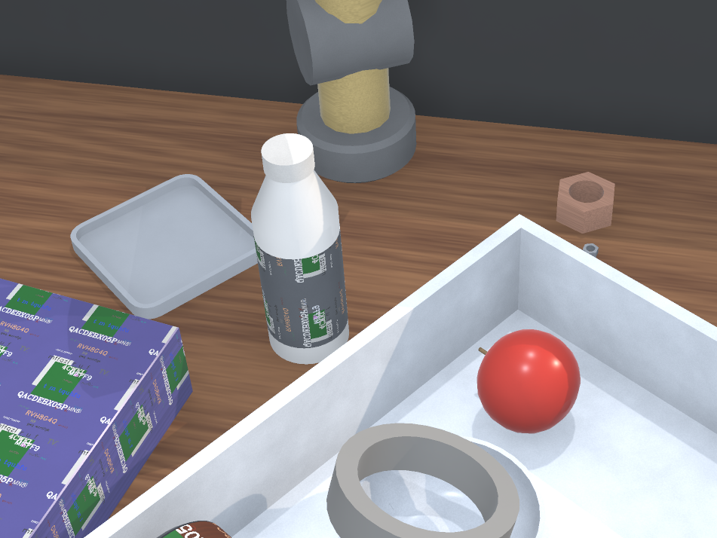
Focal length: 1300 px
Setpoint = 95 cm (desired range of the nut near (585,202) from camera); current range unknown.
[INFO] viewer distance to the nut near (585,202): 93.5 cm
